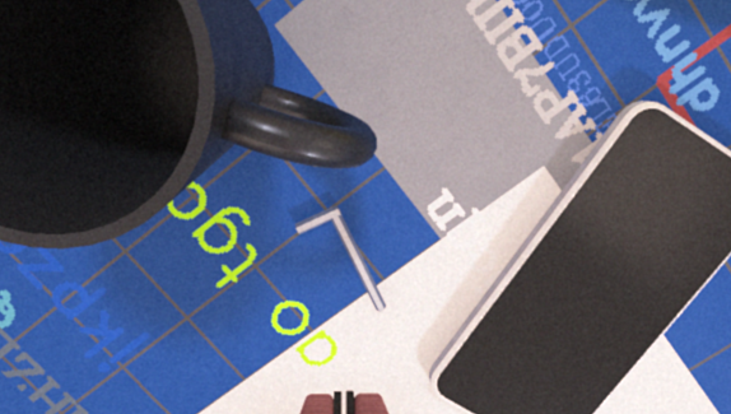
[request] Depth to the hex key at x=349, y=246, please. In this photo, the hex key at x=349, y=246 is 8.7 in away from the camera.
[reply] That's 8.7 in.
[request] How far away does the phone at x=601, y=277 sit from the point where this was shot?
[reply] Depth: 8.9 in.
